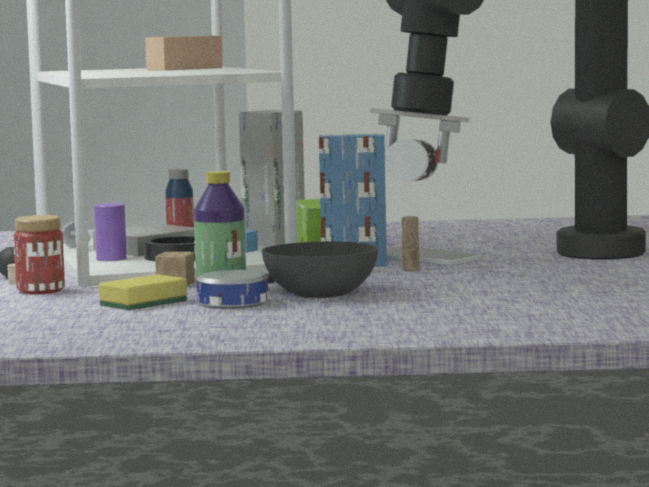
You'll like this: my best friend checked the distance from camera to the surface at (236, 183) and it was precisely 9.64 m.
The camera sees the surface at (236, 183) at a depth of 9.64 m.
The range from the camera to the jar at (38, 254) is 2.62 m.
